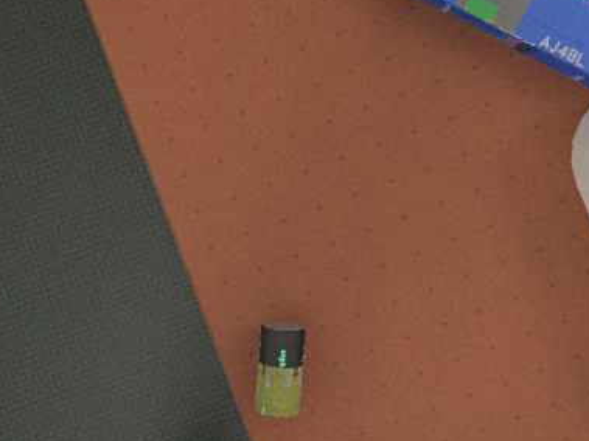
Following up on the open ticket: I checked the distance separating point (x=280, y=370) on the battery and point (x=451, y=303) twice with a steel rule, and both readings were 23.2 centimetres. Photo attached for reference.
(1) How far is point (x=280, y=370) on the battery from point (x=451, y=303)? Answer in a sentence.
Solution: The 3D distance between point (x=280, y=370) on the battery and point (x=451, y=303) comes to 23.2 centimetres.
